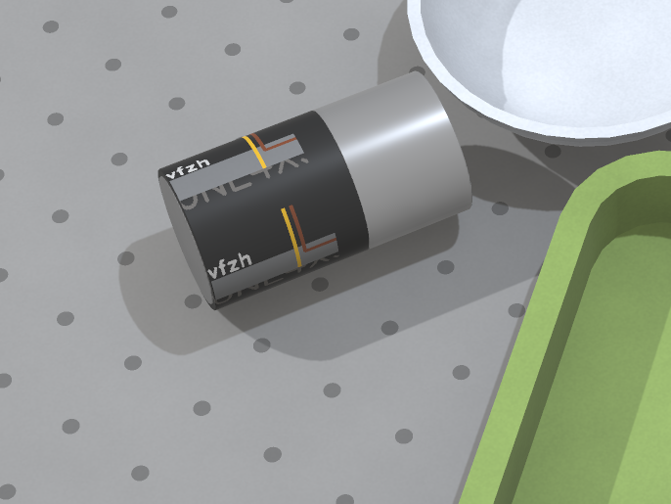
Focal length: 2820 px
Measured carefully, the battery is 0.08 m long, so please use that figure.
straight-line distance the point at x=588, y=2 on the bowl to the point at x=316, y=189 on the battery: 0.12 m
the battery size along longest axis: 0.08 m
